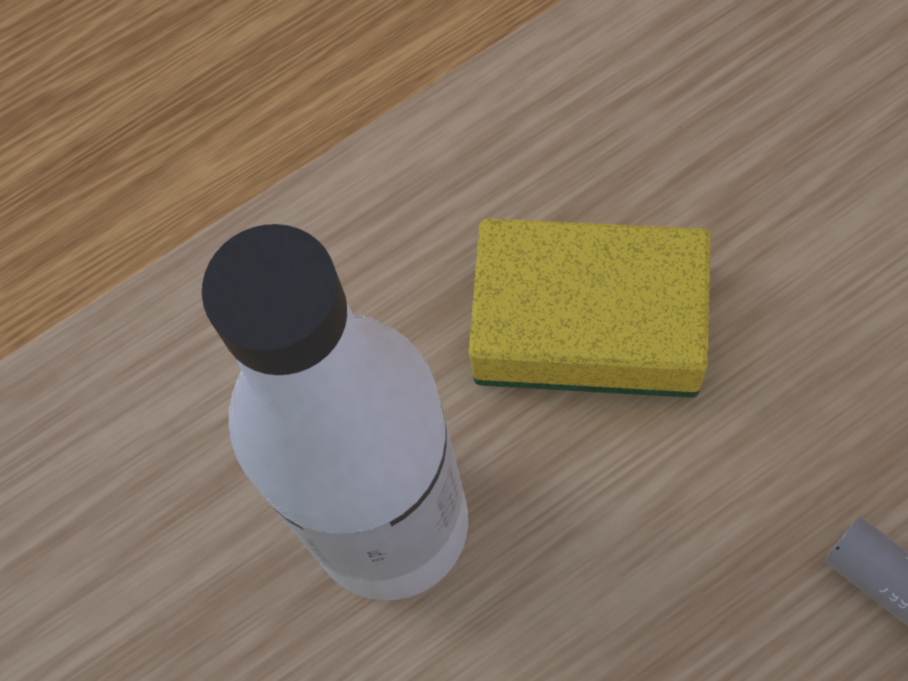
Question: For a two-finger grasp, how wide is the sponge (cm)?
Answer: 8.6

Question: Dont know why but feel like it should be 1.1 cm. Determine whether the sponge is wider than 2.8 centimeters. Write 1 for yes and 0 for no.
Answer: 1

